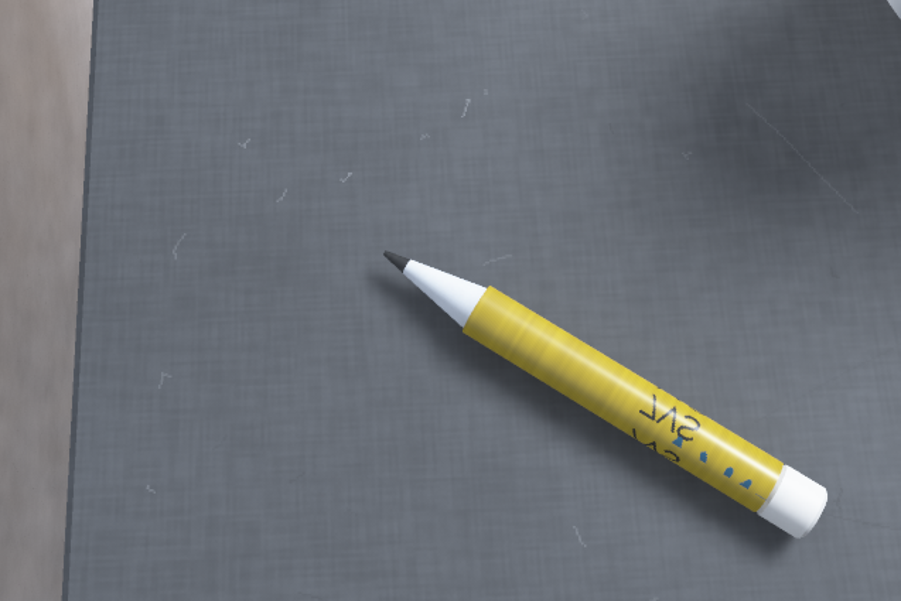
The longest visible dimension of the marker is 12 cm.
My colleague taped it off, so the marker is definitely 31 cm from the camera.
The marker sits 31 cm from the camera.
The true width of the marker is 1.3 cm.
